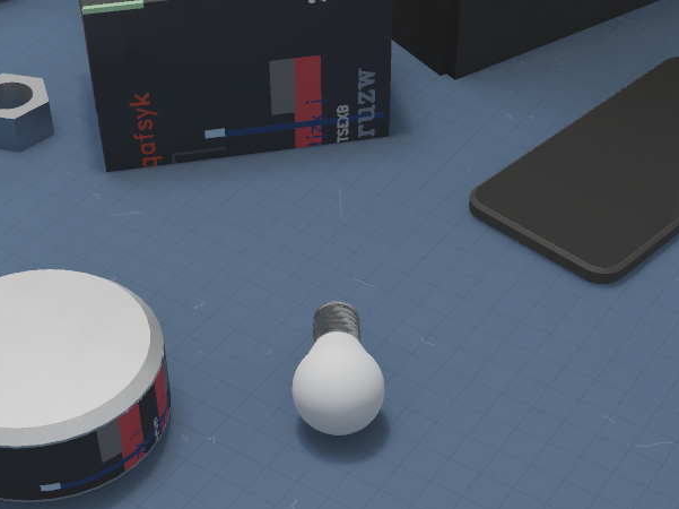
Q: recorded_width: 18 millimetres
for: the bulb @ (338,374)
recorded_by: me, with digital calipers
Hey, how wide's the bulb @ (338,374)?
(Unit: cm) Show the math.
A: Actual size = 1.8 cm (your figure)
No estimate is needed, so the answer is 1.8 cm.
